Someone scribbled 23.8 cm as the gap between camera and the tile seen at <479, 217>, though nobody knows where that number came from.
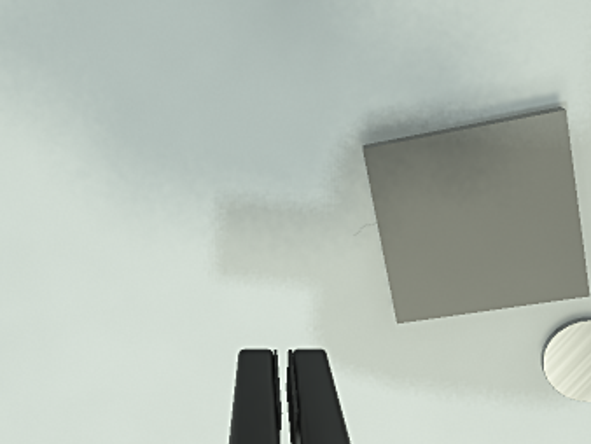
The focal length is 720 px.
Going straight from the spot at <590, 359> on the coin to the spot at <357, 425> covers 6.2 cm.
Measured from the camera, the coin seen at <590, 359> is 18.7 cm away.
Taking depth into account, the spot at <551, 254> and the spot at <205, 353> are 9.3 cm apart.
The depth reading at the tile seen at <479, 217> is 17.6 cm.
